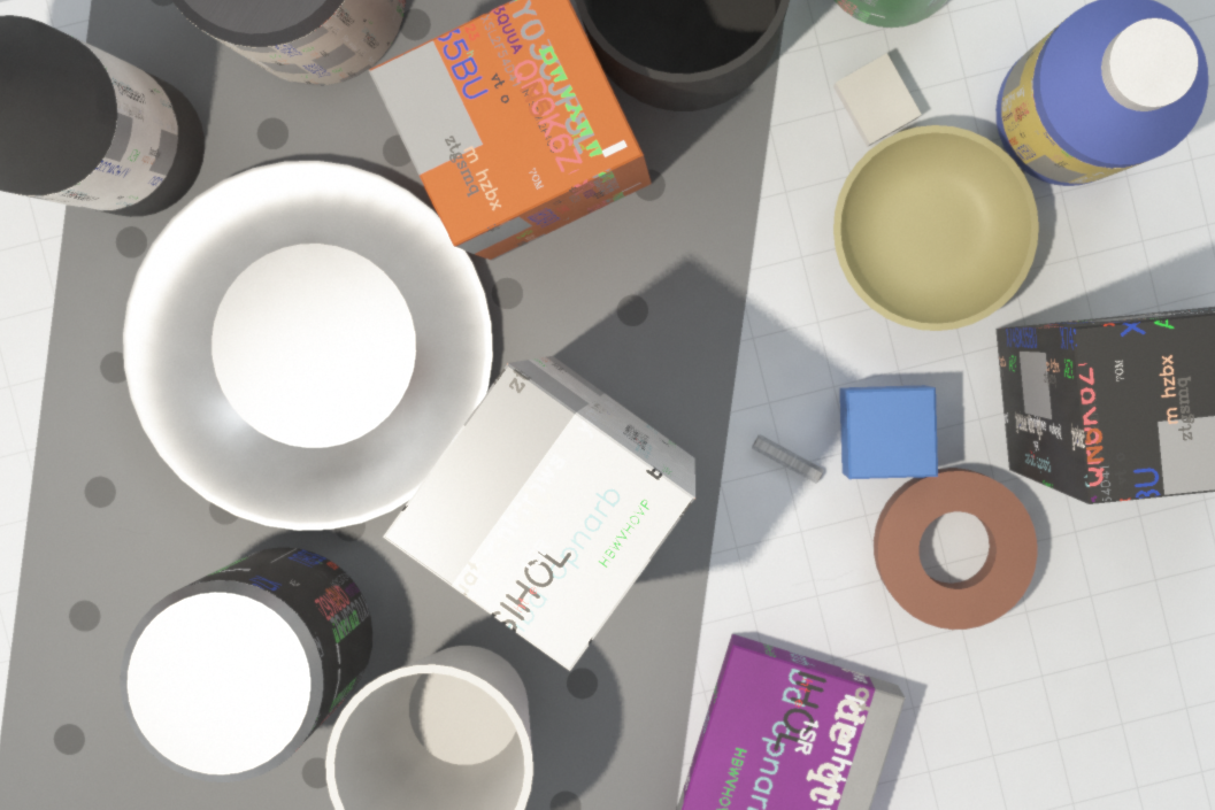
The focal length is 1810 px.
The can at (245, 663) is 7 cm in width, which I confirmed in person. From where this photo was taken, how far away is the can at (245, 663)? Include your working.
Real span = 7.0 cm, as given
Edges: (204, 576), (293, 753)
Apparent span = √((293 - 204)² + (753 - 576)²) = 198 px
Depth = focal length × real span / apparent span = 1810 × 7.0 / 198 = 64.0 cm
